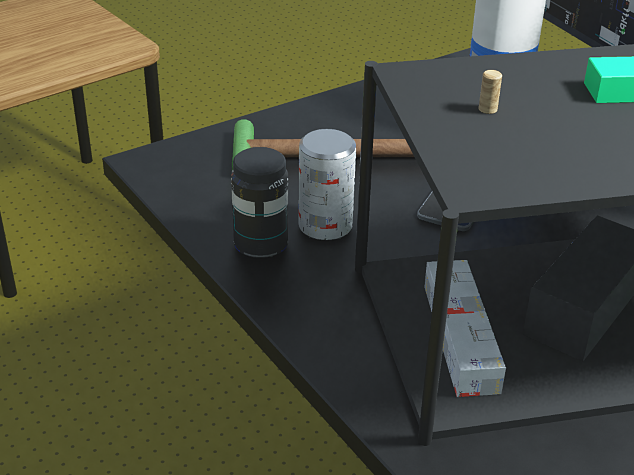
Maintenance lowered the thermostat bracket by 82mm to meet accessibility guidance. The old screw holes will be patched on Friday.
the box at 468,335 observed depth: 1014mm
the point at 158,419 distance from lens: 1867mm
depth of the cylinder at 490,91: 924mm
